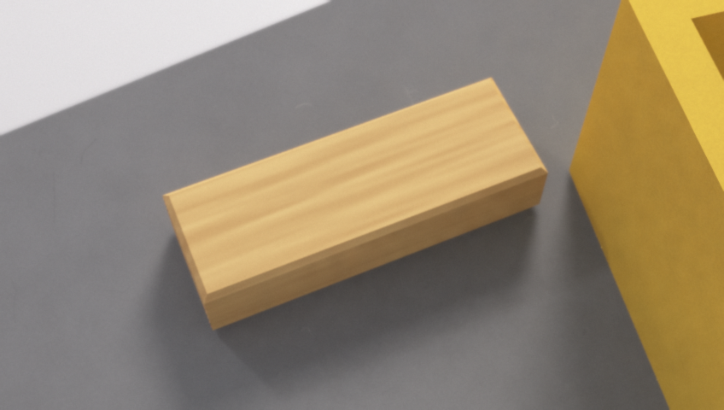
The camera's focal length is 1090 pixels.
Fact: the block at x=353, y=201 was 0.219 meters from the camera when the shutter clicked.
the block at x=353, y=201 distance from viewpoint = 0.219 meters.
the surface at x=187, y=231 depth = 0.216 meters.
